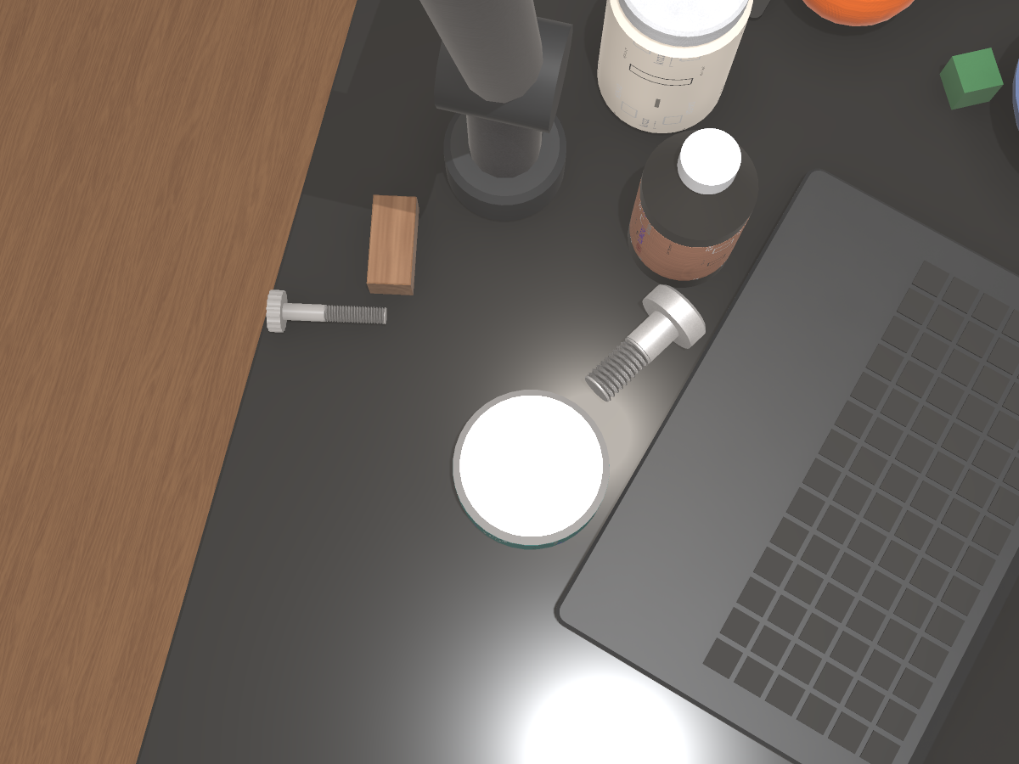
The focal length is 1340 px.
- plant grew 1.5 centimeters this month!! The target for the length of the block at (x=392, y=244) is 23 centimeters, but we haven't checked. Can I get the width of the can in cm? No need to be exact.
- 8 centimeters
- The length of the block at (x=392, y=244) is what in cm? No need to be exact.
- 6 centimeters
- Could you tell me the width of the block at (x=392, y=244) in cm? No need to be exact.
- 3 centimeters
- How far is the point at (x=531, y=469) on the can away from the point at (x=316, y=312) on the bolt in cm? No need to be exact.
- 15 centimeters
